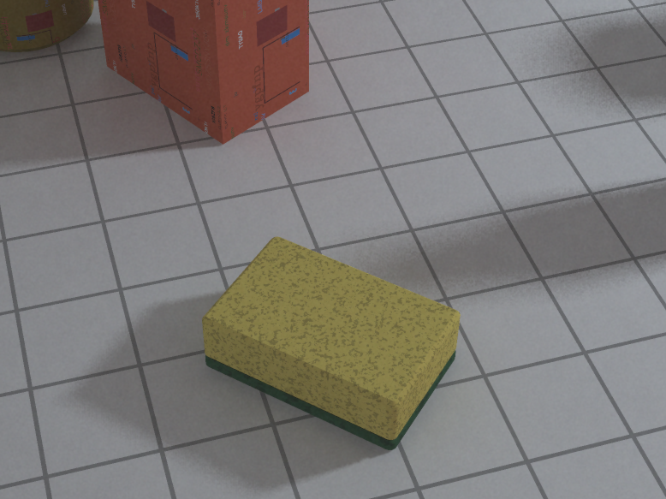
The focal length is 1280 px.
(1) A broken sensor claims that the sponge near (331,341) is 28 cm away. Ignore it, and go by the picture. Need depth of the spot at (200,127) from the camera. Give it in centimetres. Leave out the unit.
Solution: 66.8
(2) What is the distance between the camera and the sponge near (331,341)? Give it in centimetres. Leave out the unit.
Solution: 52.6
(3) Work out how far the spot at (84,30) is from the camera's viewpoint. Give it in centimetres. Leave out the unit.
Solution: 73.3
